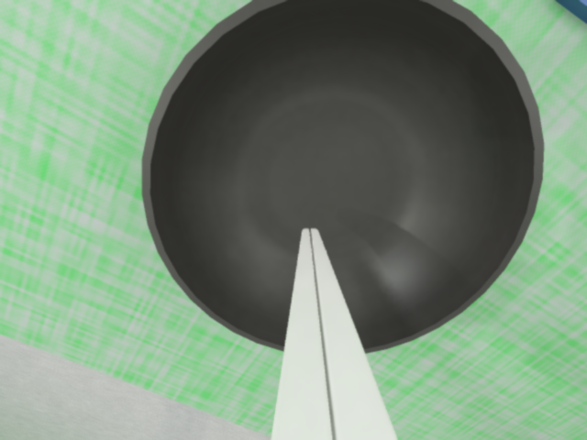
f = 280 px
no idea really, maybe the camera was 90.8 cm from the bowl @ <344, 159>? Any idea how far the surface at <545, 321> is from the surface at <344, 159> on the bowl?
About 16.6 cm
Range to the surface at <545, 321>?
About 17.6 cm
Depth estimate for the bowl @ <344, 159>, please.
About 13.3 cm
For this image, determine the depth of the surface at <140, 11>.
About 11.4 cm
